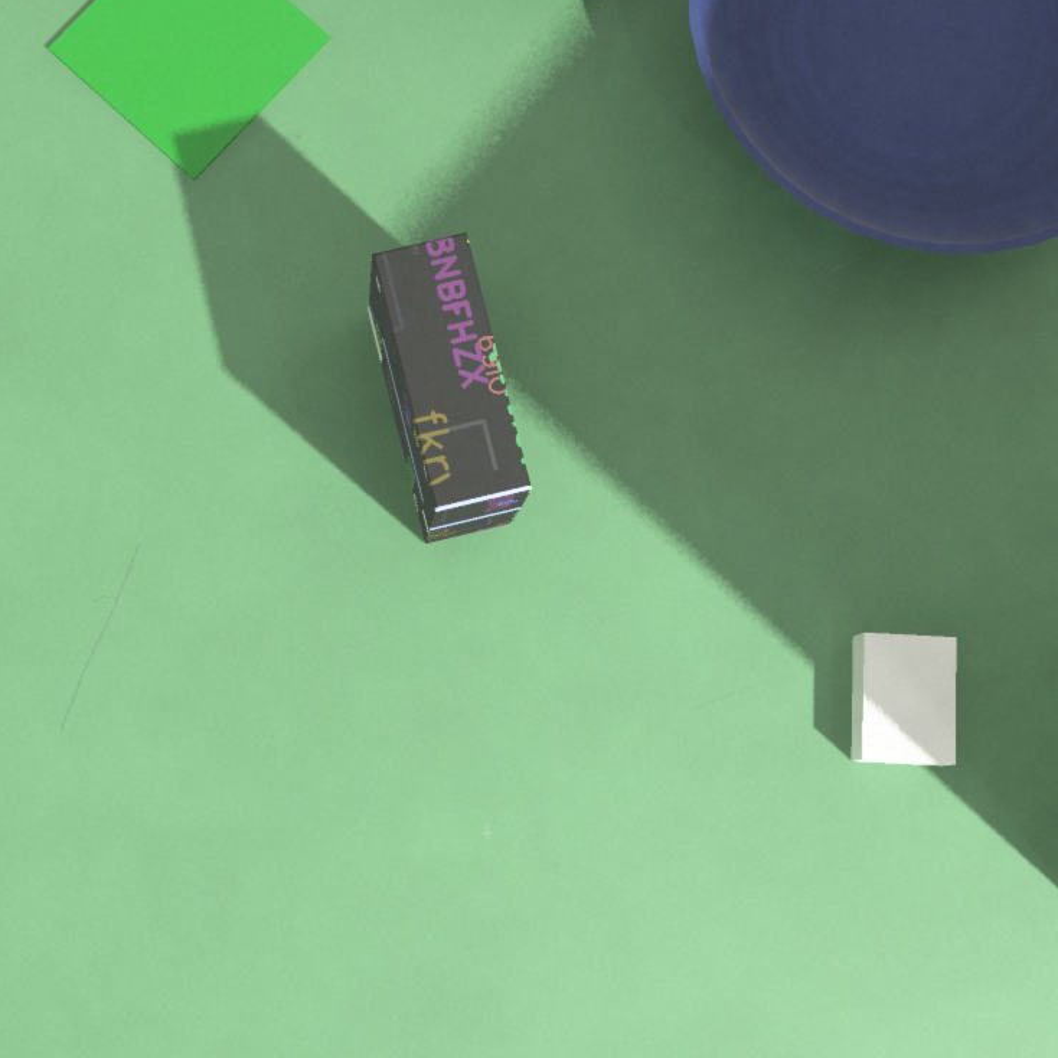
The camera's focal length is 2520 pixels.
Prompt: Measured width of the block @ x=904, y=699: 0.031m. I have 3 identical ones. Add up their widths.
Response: 0.093m

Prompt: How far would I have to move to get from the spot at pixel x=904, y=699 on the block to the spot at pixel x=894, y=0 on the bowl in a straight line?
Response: 0.23m

